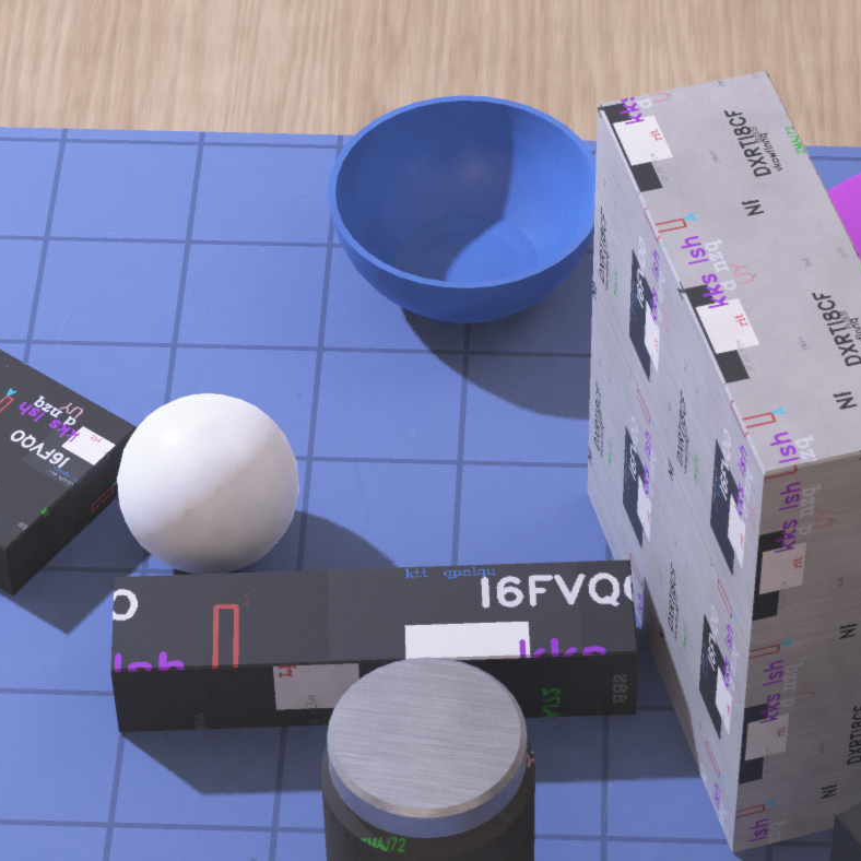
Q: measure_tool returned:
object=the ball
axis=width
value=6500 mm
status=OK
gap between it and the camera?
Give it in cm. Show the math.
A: 6500 mm can't be right, so I'll go by the picture.
Actual span ≈ 6.5 cm
Endpoints: (118, 483), (298, 483)
Span in the image = 298 - 118 = 180 px
Focal length ≈ 3480 px
Depth = focal length * actual span / span in the image = 3480 * 6.5 / 180 = 125.7 cm
